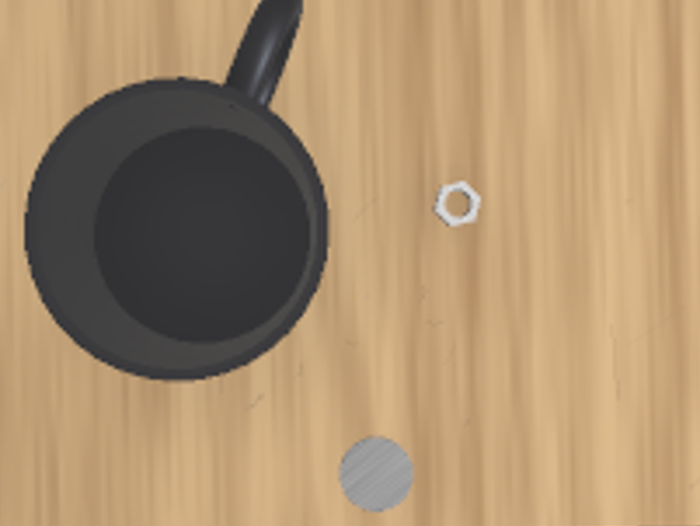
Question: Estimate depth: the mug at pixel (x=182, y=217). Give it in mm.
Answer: 351 millimeters

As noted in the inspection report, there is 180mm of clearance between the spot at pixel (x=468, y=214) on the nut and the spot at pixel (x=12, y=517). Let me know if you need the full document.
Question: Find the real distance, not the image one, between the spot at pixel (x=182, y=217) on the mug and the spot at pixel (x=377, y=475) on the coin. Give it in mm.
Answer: 107 millimeters

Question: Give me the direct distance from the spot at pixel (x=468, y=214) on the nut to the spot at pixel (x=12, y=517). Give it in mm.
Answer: 180 millimeters

